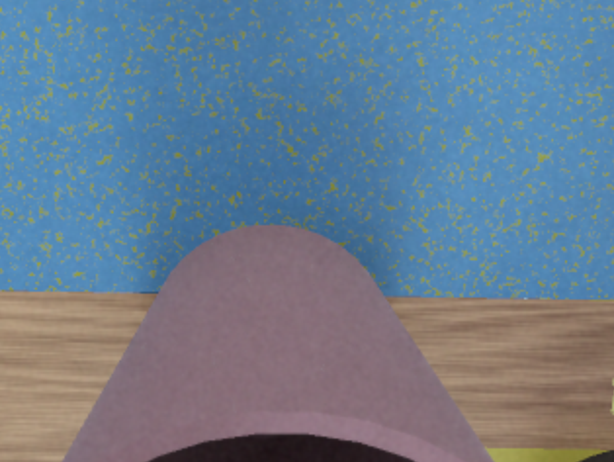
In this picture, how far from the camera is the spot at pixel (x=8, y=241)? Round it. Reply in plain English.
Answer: That's 21 cm.
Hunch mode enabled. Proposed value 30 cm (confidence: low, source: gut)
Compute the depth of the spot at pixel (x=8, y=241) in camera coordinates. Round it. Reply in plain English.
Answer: 21 cm or so.
